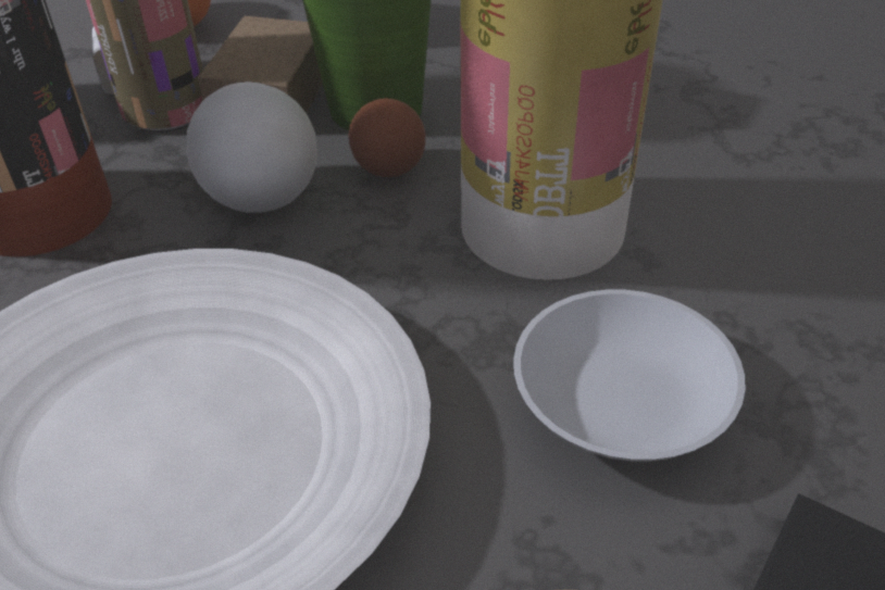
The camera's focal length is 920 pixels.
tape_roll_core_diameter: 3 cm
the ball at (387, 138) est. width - 4 cm
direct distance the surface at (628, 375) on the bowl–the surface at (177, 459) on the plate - 20 cm
